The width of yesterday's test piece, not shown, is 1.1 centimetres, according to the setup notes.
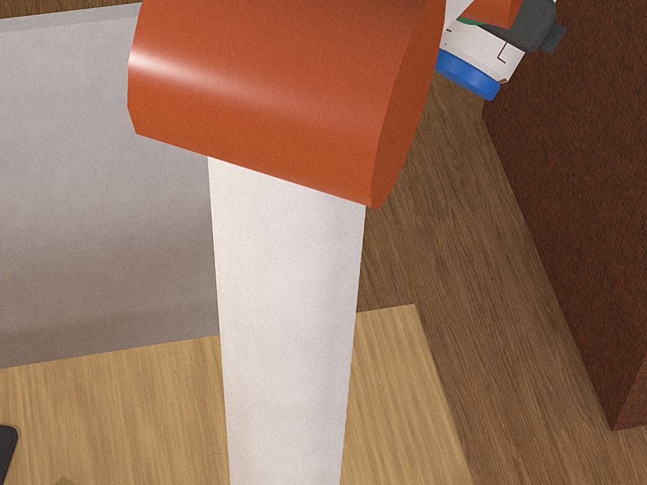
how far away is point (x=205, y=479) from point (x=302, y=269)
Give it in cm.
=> 69.9 centimetres
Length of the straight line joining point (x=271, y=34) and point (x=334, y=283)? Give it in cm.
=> 14.1 centimetres
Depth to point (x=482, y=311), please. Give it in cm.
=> 214.9 centimetres
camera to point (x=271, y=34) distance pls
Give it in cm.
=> 41.6 centimetres
